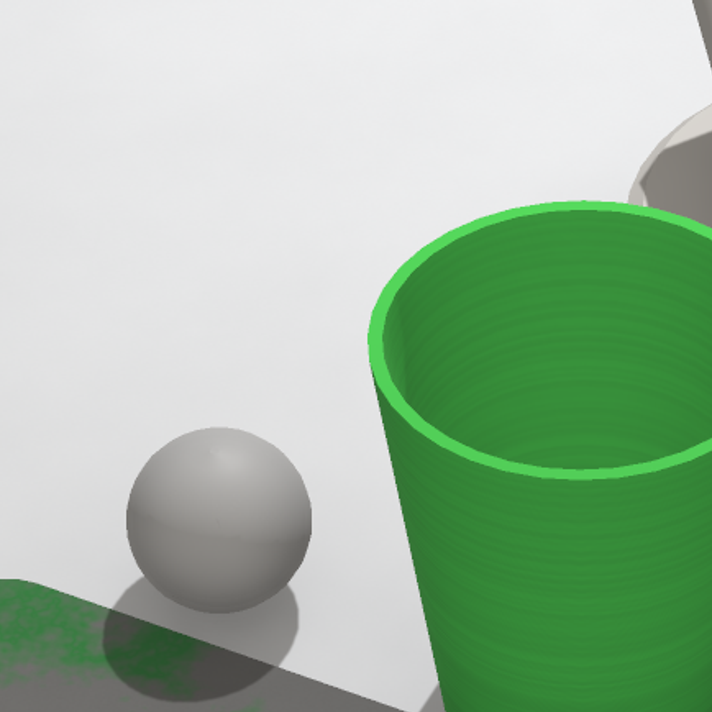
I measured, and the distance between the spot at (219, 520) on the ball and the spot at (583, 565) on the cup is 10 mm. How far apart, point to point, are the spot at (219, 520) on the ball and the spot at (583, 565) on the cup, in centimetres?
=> That 10 mm doesn't fit this picture. I'd estimate 10 centimetres.
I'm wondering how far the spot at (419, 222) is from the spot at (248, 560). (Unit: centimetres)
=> ~15 centimetres
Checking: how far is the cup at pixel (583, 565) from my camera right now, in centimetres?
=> ~111 centimetres
